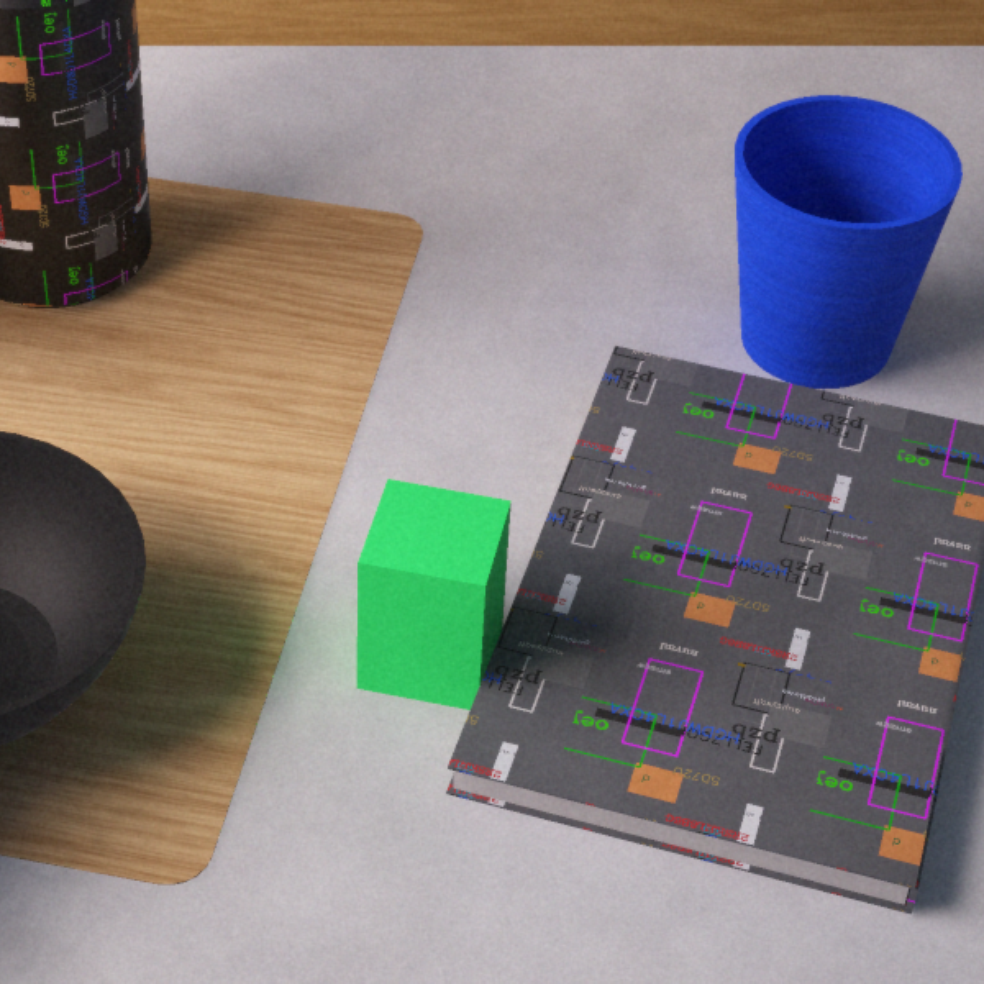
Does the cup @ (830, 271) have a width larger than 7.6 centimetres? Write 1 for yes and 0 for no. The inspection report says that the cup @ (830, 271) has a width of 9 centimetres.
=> 1
